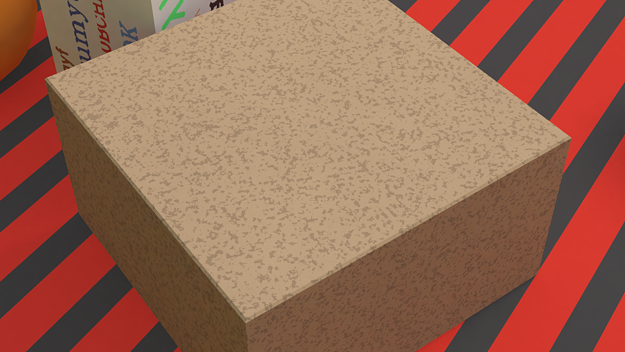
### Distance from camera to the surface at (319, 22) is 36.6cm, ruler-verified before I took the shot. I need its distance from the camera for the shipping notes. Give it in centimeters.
36.6

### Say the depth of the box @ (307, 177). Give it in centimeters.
30.8

